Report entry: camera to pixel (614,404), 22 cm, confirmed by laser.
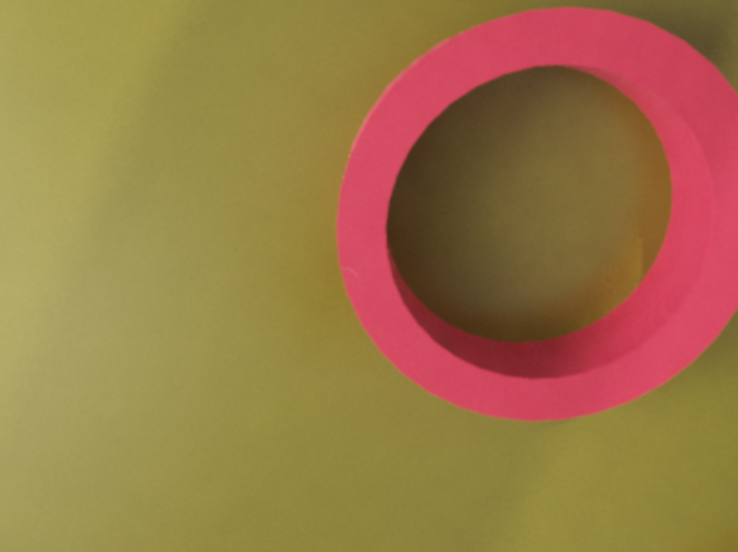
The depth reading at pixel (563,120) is 22.4 cm.
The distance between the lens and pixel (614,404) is 22 cm.
